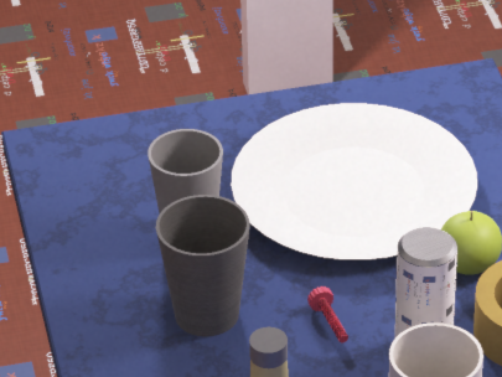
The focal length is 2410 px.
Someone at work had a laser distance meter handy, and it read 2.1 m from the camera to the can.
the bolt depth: 2.2 m
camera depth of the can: 2.1 m
